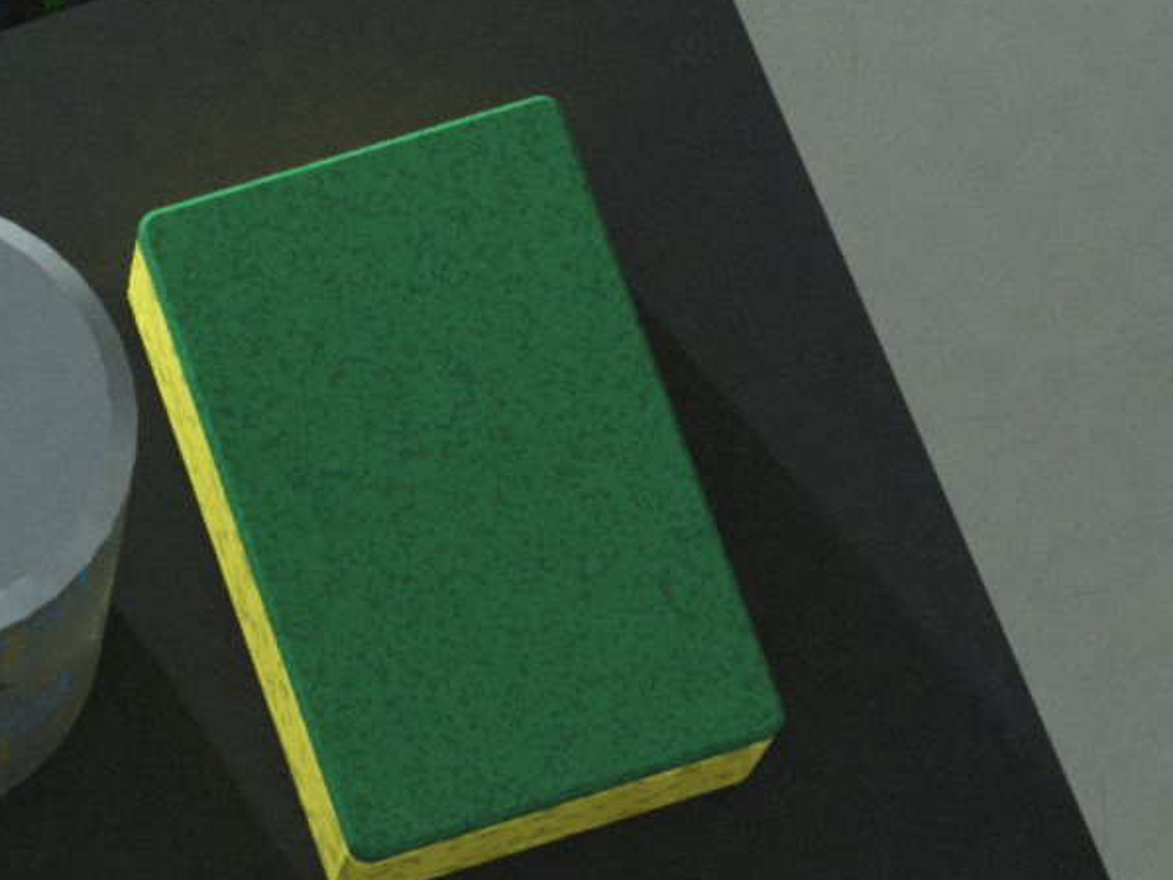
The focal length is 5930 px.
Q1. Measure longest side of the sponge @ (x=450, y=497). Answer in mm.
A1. 111

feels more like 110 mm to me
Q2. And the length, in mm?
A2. 111

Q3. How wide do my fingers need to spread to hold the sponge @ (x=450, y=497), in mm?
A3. 73

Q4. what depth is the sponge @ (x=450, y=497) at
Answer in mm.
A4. 908

